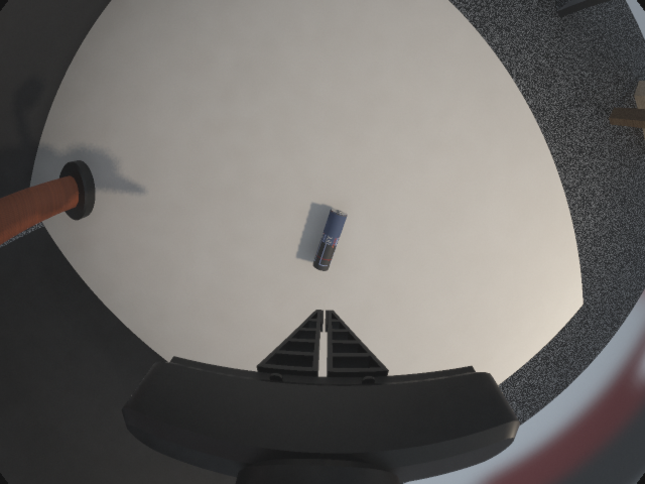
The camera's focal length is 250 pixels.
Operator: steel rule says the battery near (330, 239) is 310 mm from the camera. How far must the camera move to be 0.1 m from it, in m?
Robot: 0.21
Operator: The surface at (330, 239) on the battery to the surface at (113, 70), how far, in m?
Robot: 0.459
